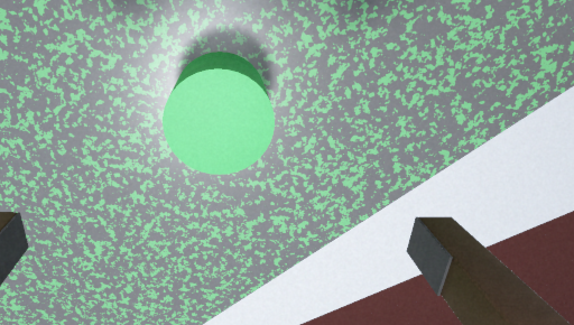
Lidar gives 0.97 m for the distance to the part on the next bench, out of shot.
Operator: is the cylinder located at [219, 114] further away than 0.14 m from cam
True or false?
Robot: true
